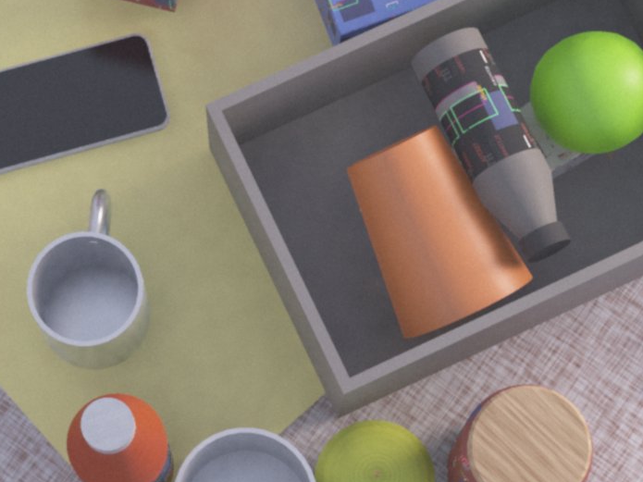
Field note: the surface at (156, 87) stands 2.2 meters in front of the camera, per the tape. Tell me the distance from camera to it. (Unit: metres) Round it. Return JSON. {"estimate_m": 2.2}
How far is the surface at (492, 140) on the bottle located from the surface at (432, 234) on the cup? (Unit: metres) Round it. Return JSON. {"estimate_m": 0.1}
